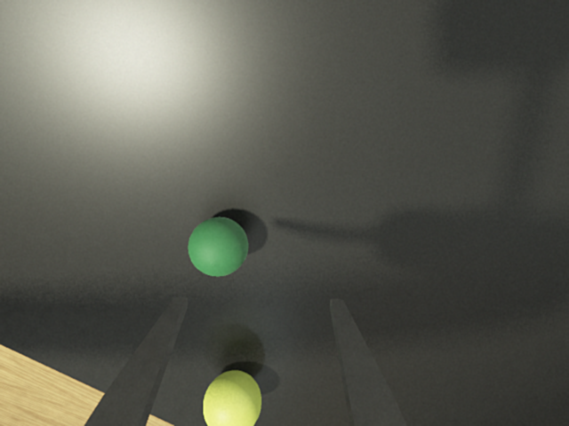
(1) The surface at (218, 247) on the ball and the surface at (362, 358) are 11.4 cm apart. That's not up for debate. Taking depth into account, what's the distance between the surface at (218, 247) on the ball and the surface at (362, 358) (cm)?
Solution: It comes to 11.4 centimetres.
